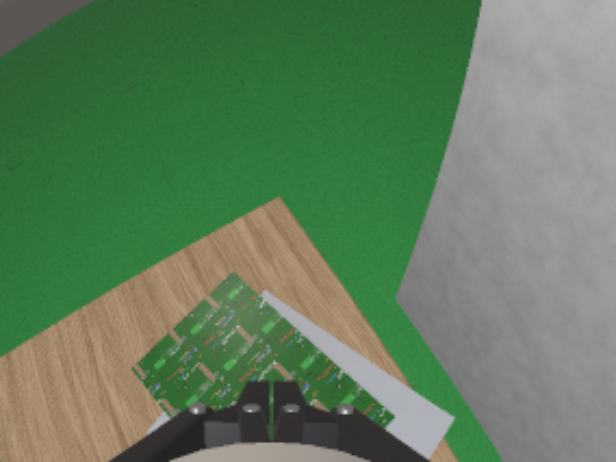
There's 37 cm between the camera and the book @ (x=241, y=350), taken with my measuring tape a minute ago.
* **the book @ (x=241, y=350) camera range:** 37 cm
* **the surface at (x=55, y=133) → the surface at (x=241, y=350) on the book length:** 218 cm
